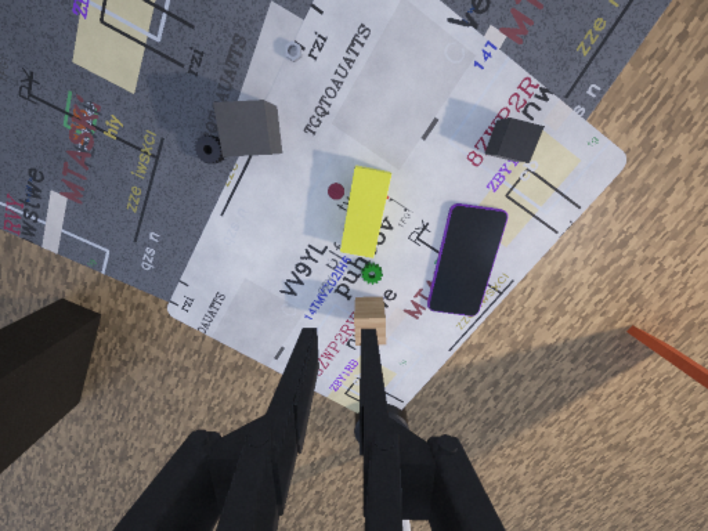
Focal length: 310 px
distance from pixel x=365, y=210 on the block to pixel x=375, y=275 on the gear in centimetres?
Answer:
9.5
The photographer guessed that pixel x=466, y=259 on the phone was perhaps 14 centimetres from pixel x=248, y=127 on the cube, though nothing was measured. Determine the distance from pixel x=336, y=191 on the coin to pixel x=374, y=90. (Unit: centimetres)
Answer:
12
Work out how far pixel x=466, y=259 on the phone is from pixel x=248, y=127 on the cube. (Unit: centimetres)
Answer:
30.3
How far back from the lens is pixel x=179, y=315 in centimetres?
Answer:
46.7
